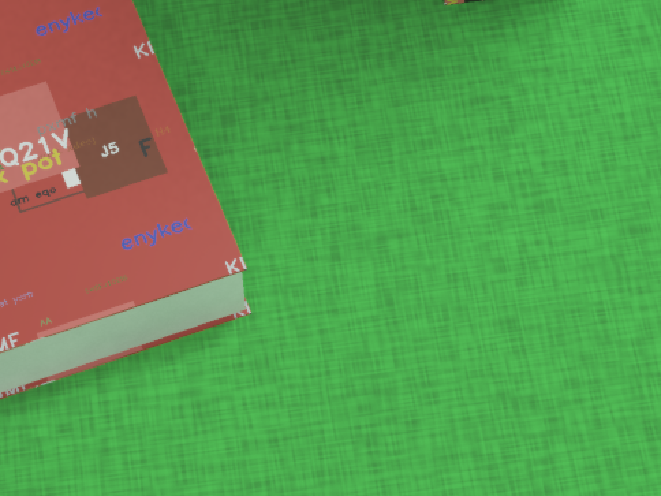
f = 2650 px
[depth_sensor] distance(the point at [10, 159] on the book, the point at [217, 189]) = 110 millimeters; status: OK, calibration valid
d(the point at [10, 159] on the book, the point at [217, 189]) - 110 millimeters.
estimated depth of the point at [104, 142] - 1316 millimeters.
